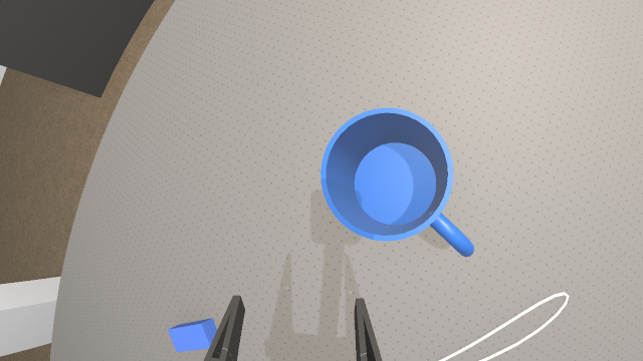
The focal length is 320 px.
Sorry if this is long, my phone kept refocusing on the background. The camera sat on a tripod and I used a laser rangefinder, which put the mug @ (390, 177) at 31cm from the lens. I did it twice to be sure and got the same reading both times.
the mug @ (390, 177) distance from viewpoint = 31cm
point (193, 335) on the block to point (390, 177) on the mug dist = 30cm
